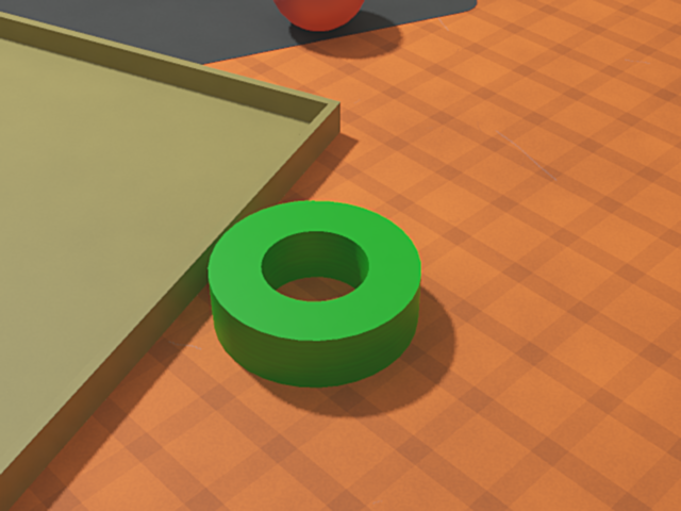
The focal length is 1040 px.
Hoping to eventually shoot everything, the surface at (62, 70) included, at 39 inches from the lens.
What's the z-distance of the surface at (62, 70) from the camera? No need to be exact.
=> I'd estimate 17 inches.
